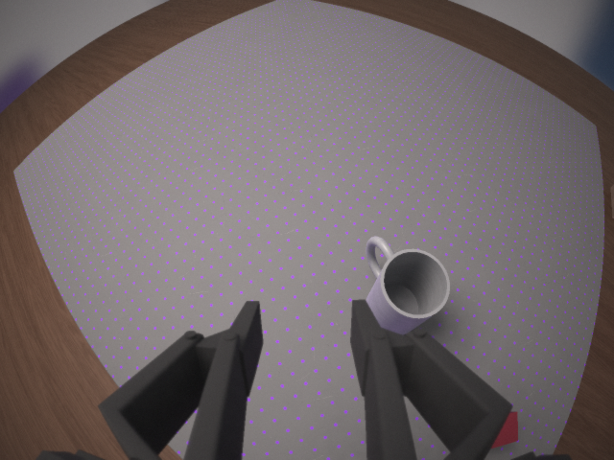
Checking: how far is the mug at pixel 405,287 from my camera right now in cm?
Approximately 33.1 centimetres.
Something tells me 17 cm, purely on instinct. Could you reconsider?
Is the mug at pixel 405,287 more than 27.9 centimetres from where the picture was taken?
Yep.
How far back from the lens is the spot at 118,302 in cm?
Approximately 32.8 centimetres.
